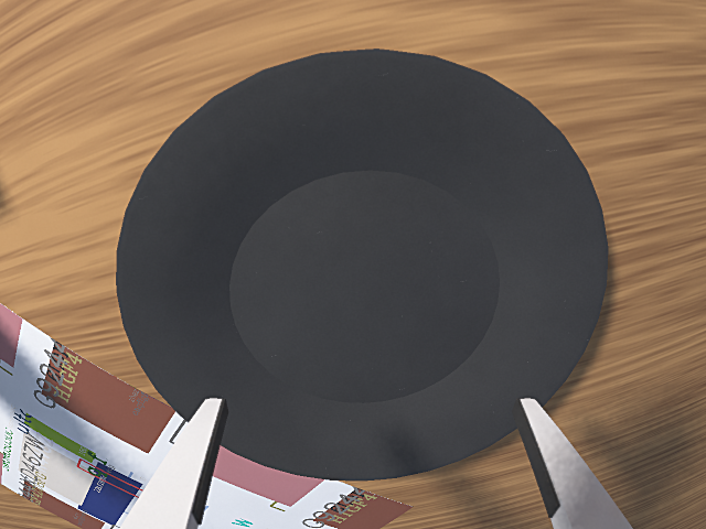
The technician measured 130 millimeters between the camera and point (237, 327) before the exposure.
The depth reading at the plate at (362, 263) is 122 millimeters.
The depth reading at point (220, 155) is 98 millimeters.
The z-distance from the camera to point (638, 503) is 211 millimeters.
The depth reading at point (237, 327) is 130 millimeters.
